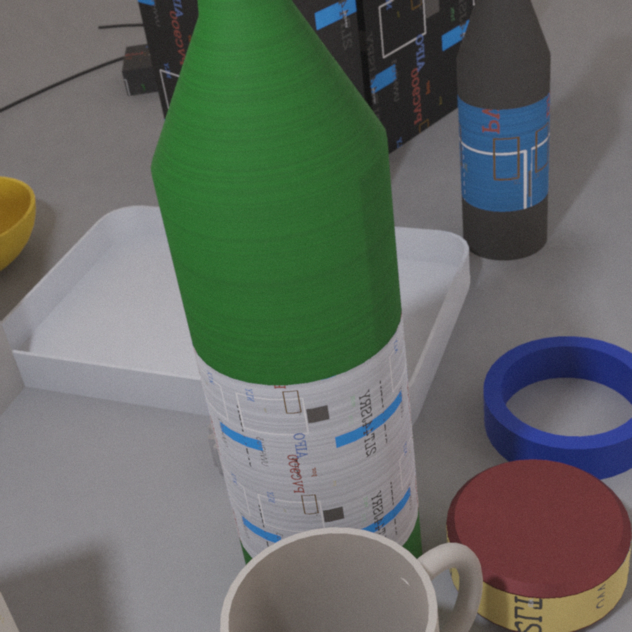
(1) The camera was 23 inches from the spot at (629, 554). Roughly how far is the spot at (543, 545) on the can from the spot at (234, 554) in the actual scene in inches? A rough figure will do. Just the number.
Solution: 8
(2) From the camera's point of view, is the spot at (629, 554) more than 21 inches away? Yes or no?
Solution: yes
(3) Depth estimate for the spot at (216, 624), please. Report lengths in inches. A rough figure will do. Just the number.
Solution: 24
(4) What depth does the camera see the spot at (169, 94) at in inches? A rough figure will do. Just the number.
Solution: 40
